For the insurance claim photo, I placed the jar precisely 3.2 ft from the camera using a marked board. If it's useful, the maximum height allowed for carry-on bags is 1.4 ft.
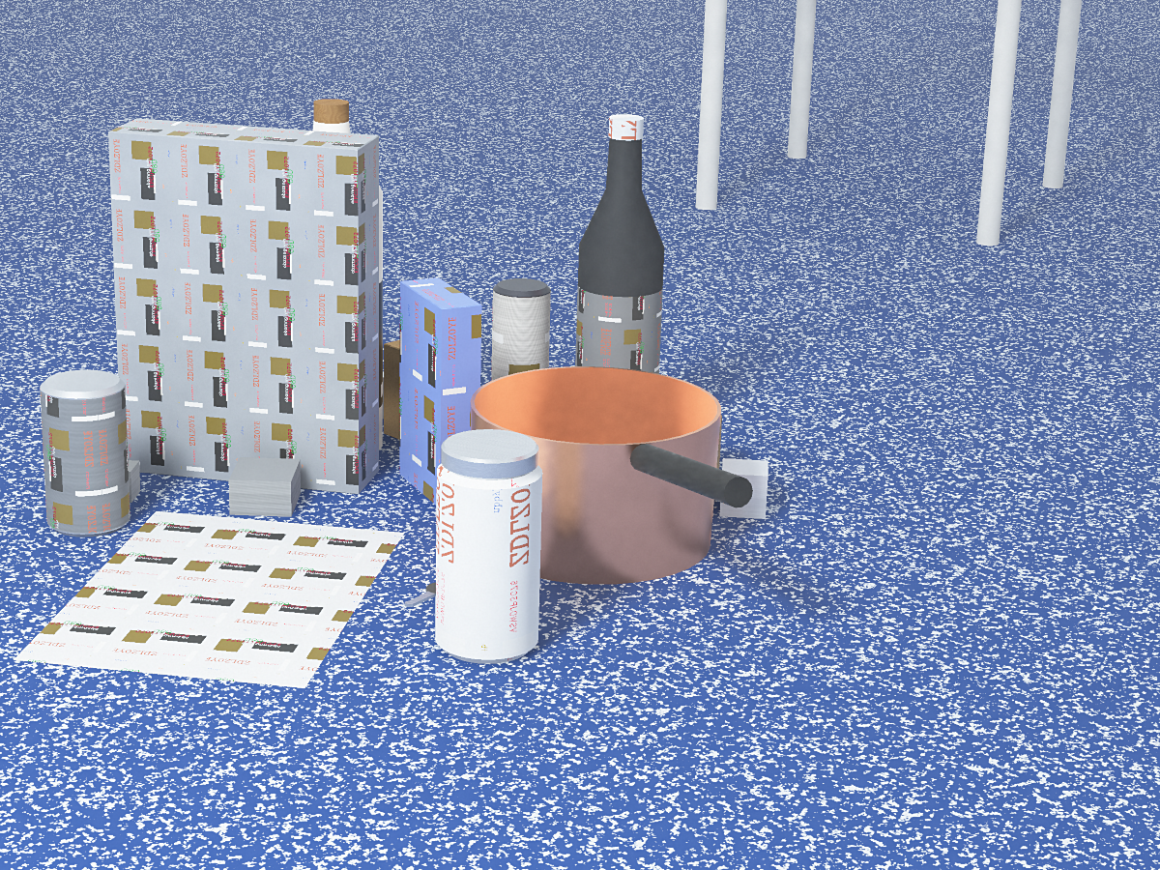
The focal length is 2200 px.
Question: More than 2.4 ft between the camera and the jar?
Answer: yes

